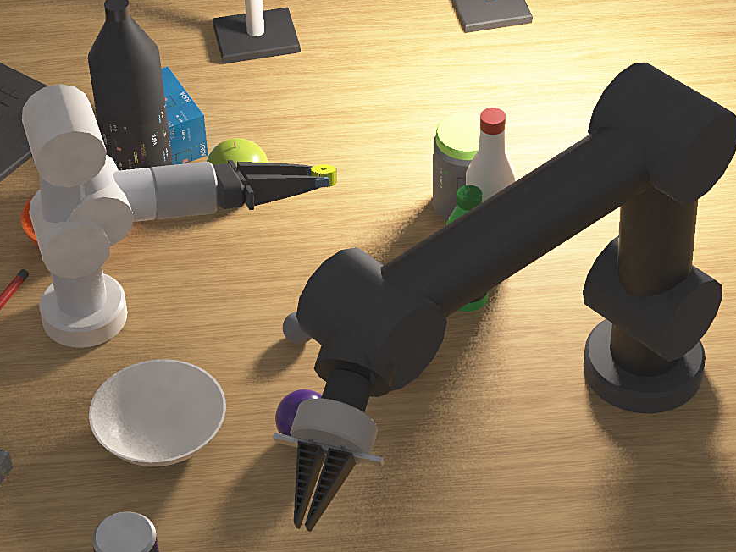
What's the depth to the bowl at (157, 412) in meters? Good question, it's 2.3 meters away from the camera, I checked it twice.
2.3 meters

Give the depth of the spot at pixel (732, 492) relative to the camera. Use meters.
2.2 meters

